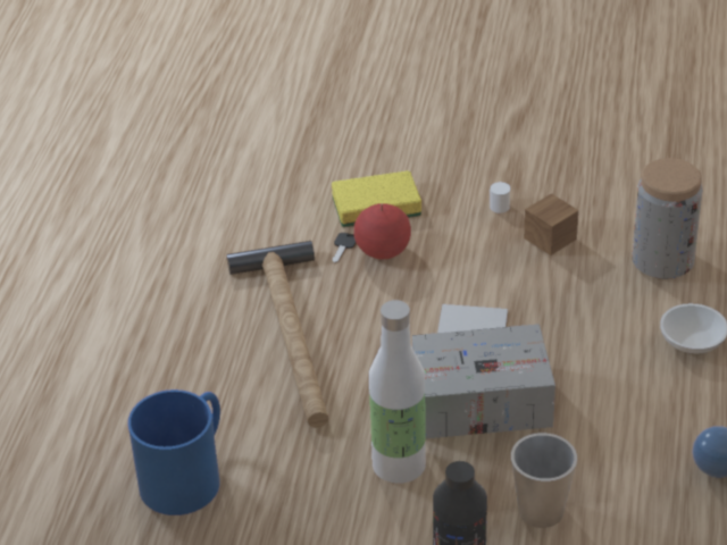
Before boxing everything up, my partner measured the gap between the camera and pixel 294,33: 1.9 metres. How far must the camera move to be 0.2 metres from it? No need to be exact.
1.7 metres
